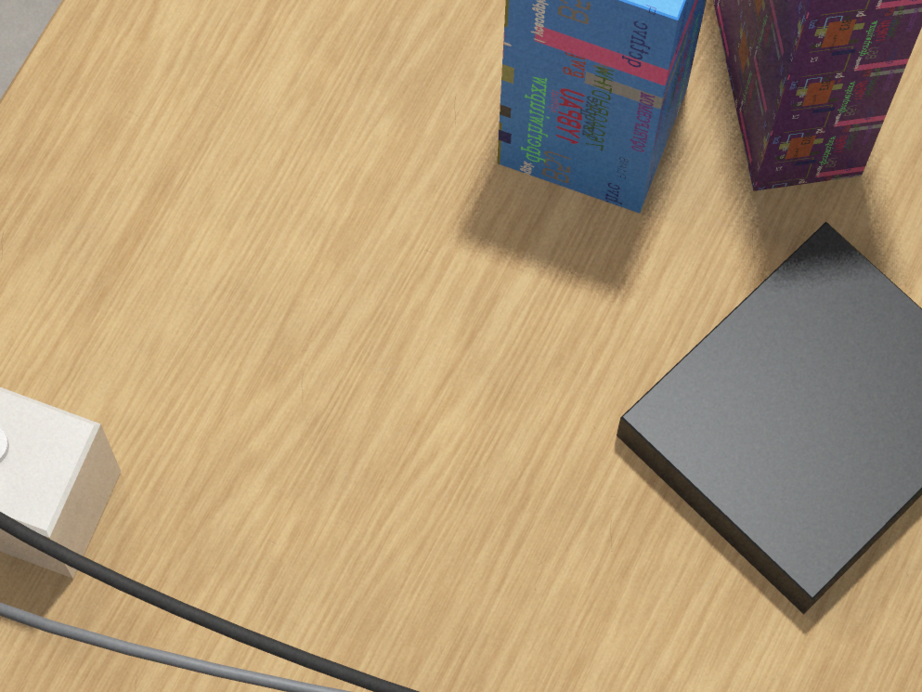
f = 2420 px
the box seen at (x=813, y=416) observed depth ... 111.2 cm
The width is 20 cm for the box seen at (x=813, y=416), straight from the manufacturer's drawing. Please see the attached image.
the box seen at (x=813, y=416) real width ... 20 cm
